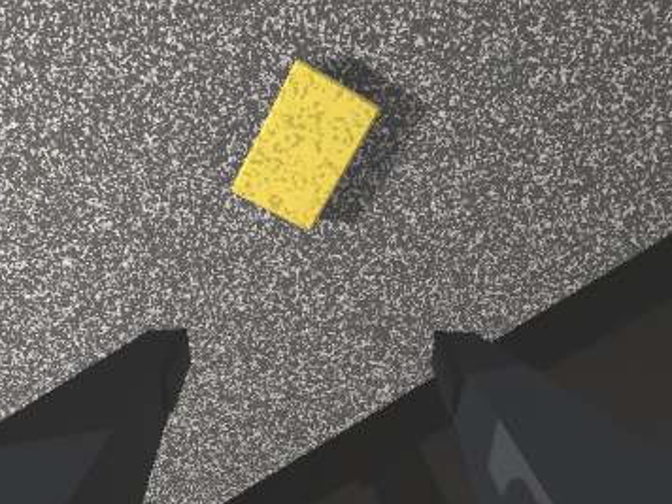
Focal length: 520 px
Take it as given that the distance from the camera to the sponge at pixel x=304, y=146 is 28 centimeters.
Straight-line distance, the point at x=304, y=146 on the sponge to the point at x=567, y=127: 15.7 centimeters.
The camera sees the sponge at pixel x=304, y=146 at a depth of 28 centimeters.
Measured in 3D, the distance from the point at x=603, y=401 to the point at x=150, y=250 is 53.9 centimeters.
